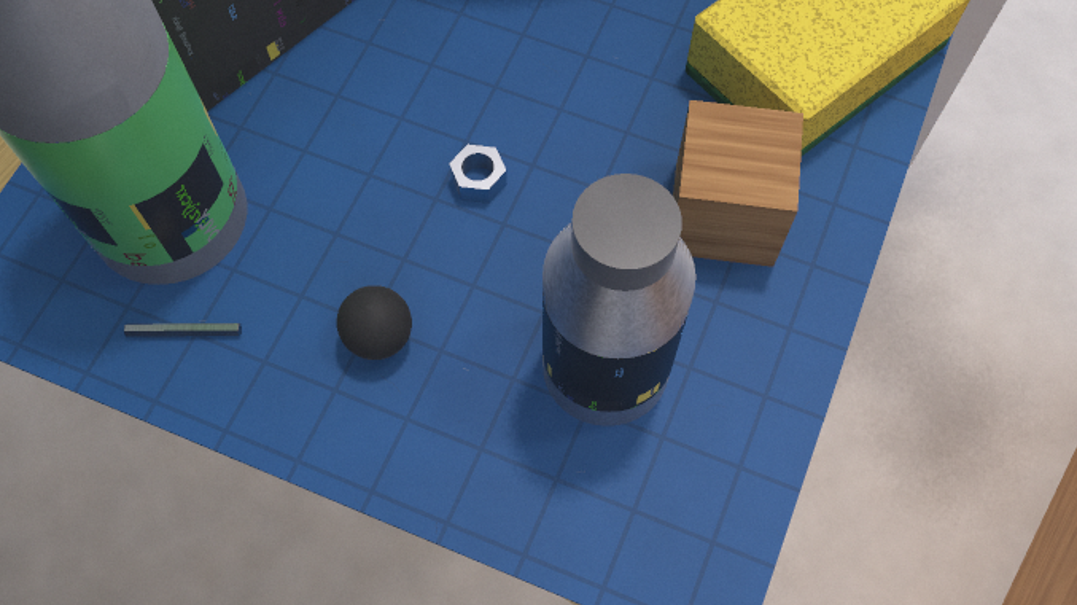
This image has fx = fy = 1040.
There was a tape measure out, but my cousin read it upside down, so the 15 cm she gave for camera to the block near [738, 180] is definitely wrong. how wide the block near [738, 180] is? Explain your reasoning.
Depth ~ 36.4 cm
Edge pixels: (675, 176), (798, 191)
Size in pixels = sqrt((798 - 675)**2 + (191 - 176)**2) = 124 px
Real size = depth * size in pixels / focal length = 36.4 * 124 / 1040 = 4.3 cm
